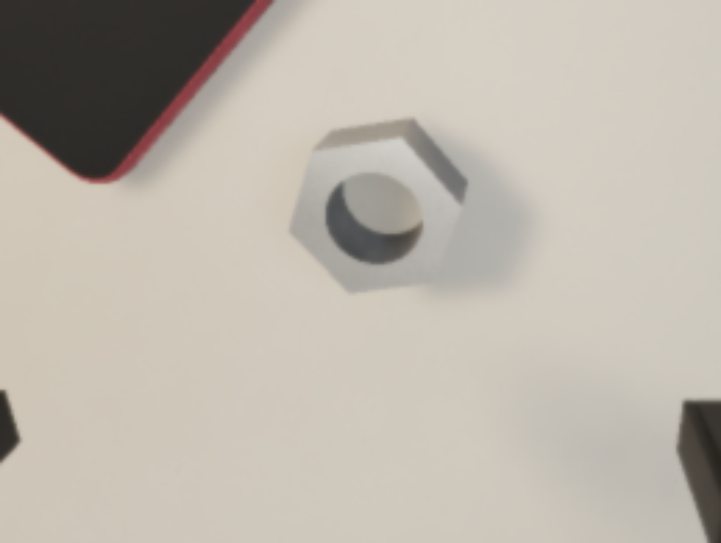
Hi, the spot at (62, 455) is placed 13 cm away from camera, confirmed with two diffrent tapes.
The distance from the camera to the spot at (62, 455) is 13 cm.
